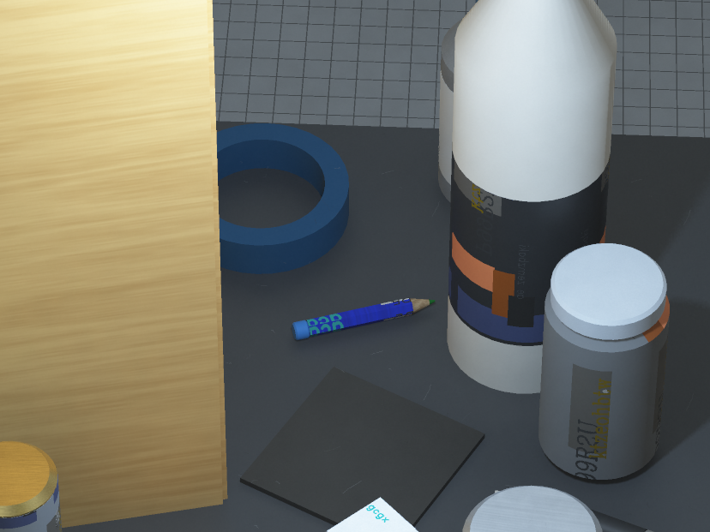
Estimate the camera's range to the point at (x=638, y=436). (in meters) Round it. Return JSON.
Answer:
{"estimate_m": 2.3}
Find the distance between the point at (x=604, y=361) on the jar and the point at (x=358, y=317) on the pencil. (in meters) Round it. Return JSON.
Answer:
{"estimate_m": 0.2}
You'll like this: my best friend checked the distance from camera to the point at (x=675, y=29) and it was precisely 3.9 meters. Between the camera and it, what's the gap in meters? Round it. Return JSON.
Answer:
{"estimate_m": 3.9}
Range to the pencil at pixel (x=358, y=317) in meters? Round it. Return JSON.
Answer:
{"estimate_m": 2.4}
